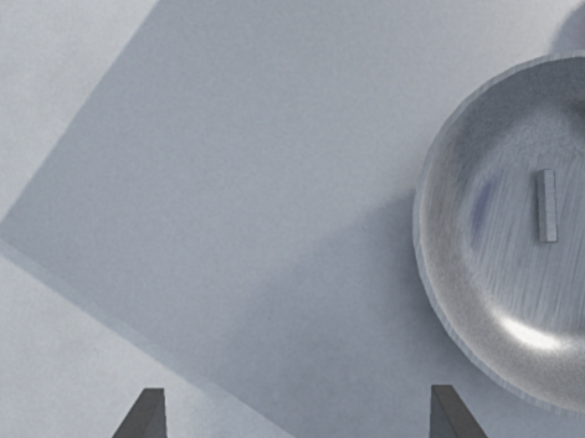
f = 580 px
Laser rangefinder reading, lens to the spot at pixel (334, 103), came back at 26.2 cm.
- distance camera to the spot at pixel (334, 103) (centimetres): 26.2
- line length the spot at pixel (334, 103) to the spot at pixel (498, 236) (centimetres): 9.2
